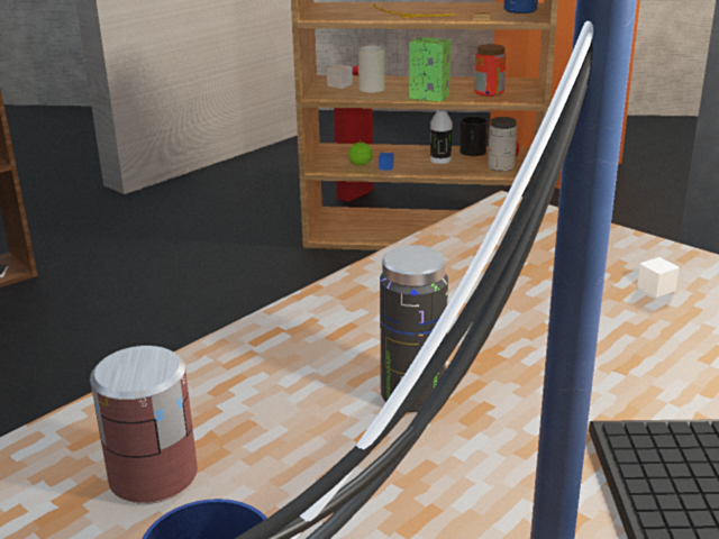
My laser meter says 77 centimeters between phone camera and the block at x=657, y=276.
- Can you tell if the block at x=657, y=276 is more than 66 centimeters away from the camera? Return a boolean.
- True
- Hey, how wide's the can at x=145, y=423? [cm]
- Approximately 5 centimeters
